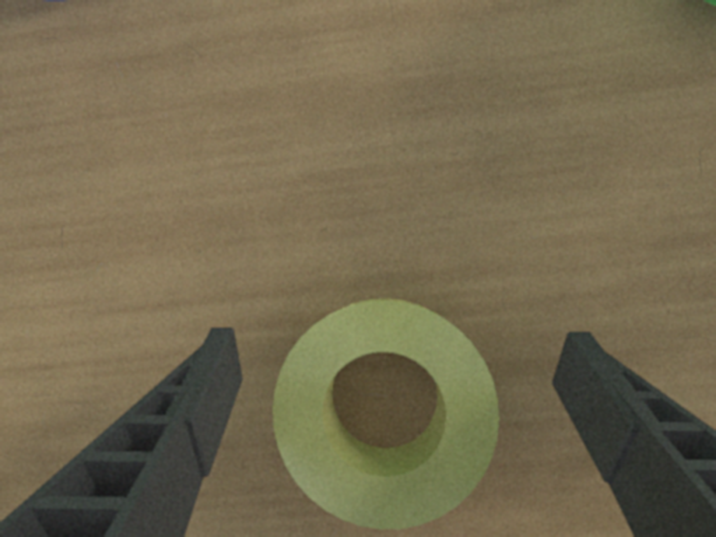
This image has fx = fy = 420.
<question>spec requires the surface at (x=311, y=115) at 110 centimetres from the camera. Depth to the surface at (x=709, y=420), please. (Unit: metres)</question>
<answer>Around 0.12 m.</answer>
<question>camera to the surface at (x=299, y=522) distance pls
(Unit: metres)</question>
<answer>Around 0.127 m.</answer>
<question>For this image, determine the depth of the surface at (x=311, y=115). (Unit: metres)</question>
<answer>Around 0.132 m.</answer>
